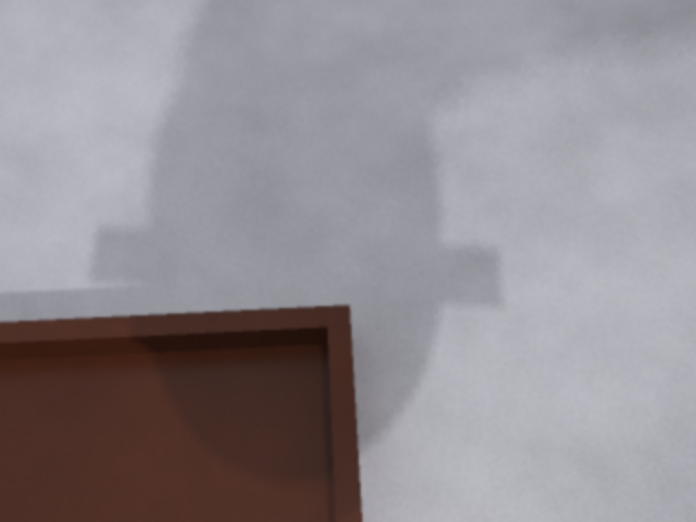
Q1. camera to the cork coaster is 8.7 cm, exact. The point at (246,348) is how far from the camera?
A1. 15.8 cm

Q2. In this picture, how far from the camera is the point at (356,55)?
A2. 20.9 cm

